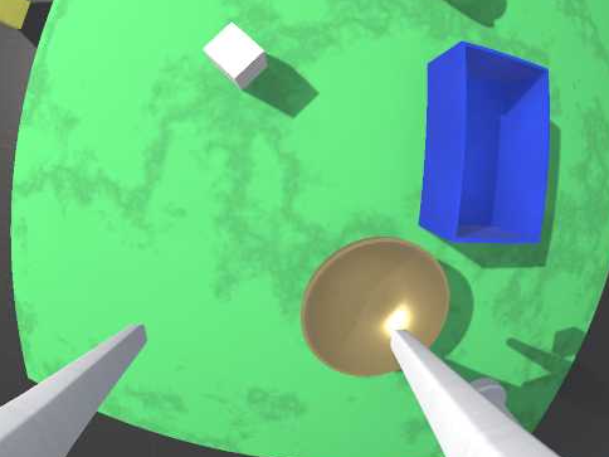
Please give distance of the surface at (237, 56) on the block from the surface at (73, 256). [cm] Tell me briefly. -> Close to 26.3cm.
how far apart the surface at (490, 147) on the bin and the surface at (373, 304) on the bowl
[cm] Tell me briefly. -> They're about 19.5cm apart.
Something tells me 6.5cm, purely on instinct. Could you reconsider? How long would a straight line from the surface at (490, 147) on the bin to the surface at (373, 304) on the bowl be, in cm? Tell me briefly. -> I'd say 19.5cm.
